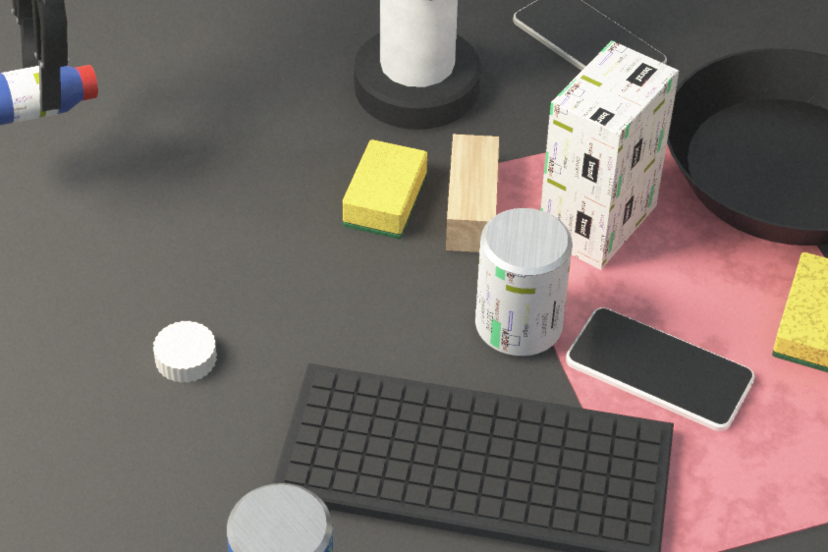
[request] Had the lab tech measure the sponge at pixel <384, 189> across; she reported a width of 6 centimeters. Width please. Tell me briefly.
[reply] Edge to edge, the sponge at pixel <384, 189> spans 6 centimeters.
